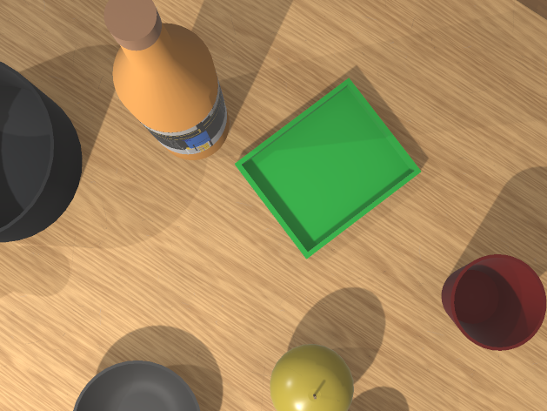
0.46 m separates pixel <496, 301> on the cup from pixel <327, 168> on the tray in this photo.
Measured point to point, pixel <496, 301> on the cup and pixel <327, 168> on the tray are 0.46 m apart.
